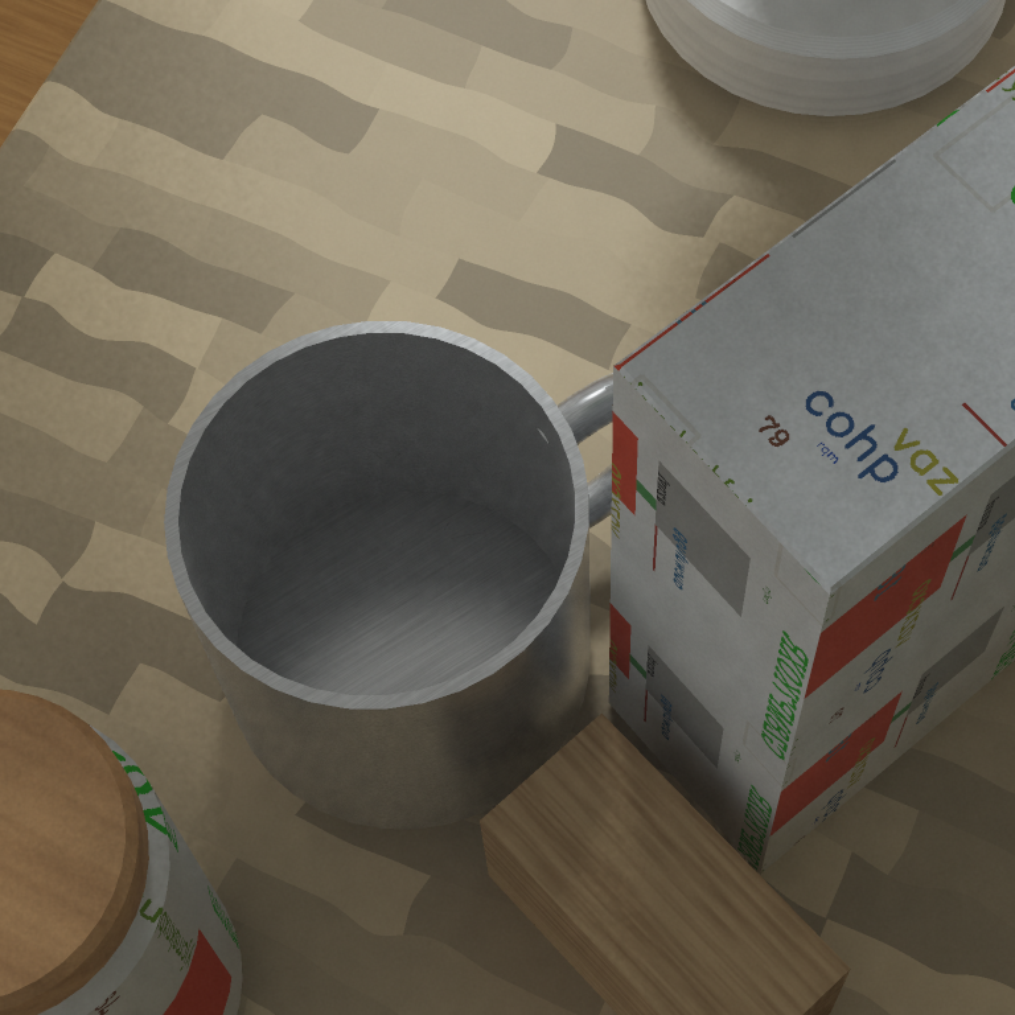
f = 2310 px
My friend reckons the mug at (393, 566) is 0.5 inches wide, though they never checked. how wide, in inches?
3.6
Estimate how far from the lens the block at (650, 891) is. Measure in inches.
19.7
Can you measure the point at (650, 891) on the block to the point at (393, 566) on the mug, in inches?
4.8
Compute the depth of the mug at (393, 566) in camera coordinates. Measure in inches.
22.8
